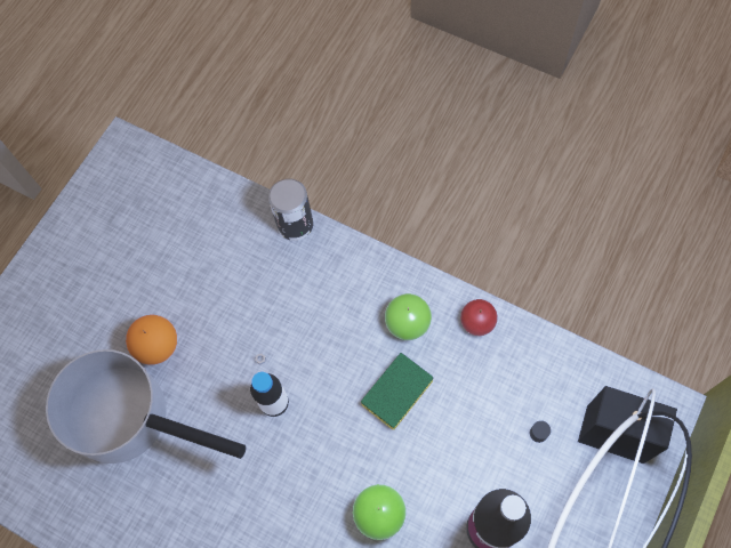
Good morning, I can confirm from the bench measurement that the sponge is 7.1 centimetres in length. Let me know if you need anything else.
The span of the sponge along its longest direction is 7.1 centimetres.
